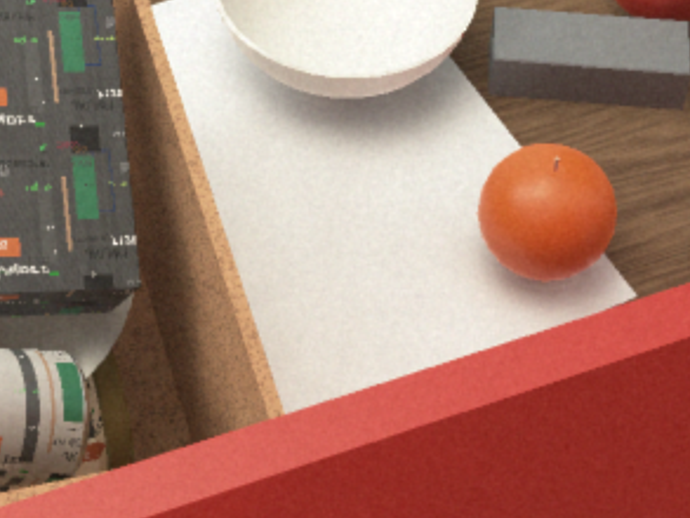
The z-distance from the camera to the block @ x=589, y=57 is 145.8 cm.
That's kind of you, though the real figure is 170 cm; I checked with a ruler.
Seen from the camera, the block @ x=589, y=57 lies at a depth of 170 cm.
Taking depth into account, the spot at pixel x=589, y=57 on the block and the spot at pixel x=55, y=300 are 51.2 cm apart.
